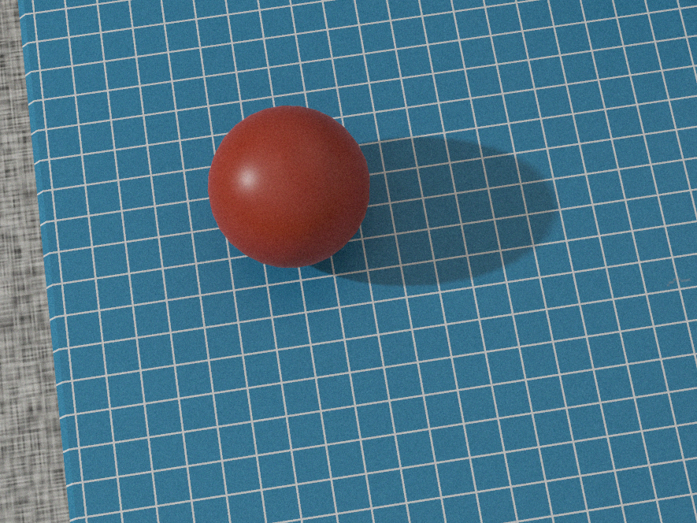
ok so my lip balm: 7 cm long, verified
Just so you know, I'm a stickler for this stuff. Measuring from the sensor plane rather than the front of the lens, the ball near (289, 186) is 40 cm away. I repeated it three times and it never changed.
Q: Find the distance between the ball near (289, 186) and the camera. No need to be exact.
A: 40 cm.
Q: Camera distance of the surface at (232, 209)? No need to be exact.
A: Depth: 41 cm.
